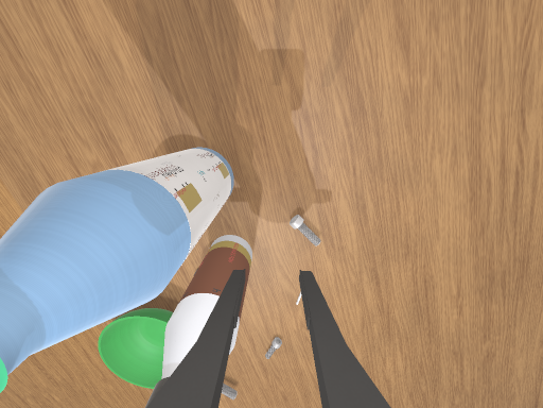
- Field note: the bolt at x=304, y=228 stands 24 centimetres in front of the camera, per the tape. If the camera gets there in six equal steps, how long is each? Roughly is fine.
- 4 centimetres
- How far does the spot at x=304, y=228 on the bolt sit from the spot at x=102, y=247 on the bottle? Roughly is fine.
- Around 19 centimetres
